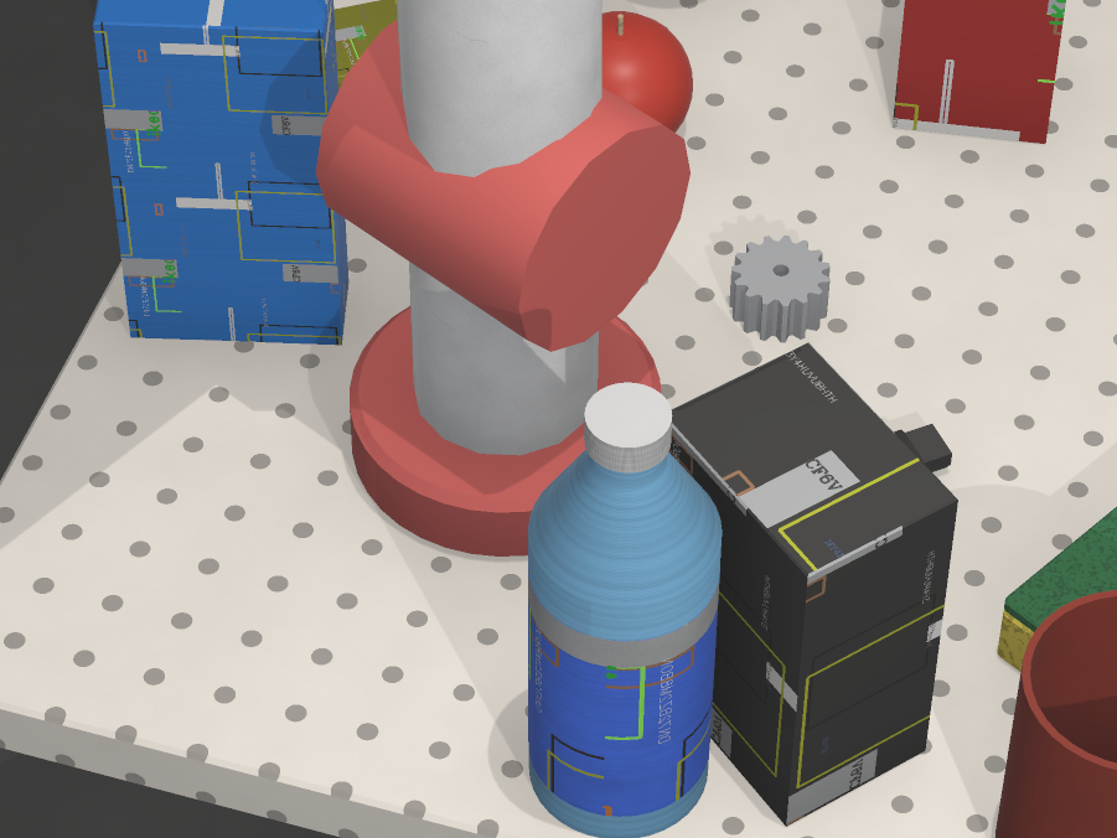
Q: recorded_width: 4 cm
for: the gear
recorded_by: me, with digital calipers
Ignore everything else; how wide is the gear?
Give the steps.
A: Real size = 4.0 cm (as stated)
Answer: 4.0 cm
